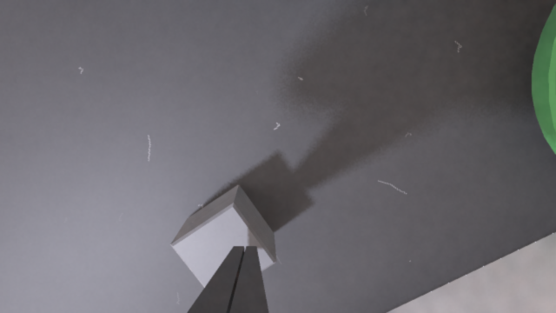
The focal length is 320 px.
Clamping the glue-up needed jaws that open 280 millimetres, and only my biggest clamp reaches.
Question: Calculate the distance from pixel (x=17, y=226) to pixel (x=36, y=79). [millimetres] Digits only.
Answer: 80

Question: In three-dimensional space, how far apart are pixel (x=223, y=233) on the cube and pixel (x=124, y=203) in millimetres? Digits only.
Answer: 68

